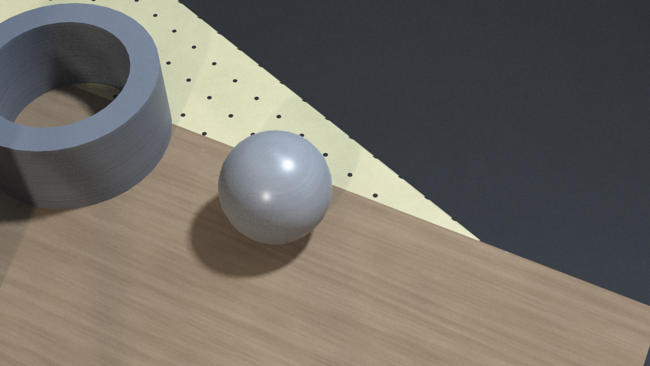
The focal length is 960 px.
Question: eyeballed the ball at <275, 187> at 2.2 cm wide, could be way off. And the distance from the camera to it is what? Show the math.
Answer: Real size ≈ 5.5 cm
Opposite edges: (218, 189), (331, 185)
Size in the image = sqrt((331 - 218)^2 + (189 - 185)^2) = 113 px
Depth = focal length * real size / size in the image = 960 * 5.5 / 113 = 46.7 cm
